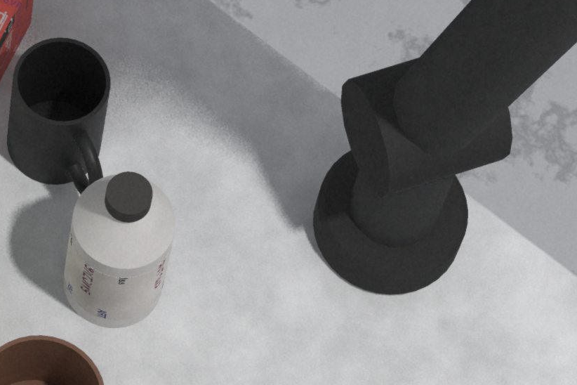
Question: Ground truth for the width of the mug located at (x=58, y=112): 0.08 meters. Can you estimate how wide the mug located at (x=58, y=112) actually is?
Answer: 0.08 meters

